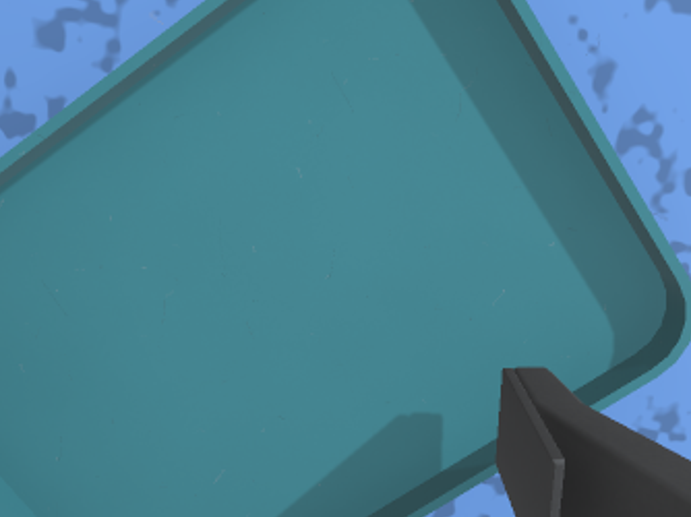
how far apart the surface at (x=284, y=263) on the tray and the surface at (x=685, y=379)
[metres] Approximately 0.091 metres.
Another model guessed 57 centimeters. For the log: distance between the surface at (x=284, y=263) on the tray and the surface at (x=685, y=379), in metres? Approximately 0.091 metres.
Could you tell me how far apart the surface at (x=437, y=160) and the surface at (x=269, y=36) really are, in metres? Approximately 0.04 metres.
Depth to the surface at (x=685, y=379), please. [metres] Approximately 0.145 metres.
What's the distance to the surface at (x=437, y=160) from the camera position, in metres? Approximately 0.134 metres.
